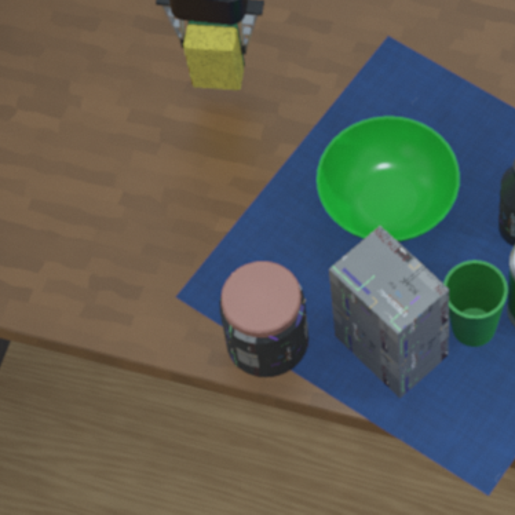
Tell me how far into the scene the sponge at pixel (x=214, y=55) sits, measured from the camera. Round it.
8 feet.
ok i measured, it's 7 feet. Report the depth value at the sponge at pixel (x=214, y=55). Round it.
7 feet.
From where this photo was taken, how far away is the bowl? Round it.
7 feet.
